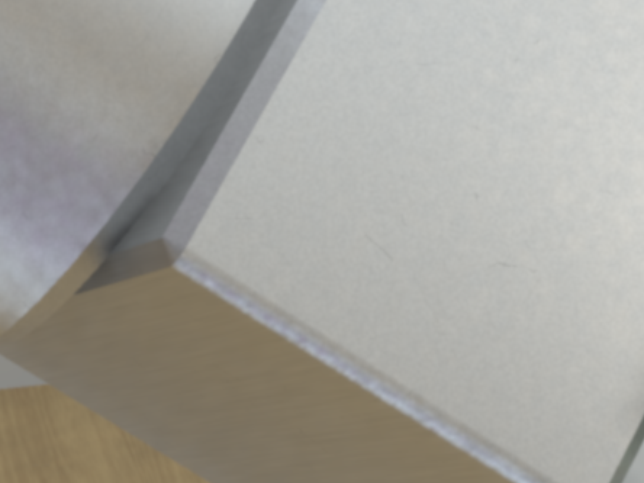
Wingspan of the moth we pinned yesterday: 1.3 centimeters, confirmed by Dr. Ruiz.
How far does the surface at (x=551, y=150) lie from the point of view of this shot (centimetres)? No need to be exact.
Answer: 35 centimeters.
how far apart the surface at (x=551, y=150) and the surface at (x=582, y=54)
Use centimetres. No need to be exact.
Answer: 1 centimeter.
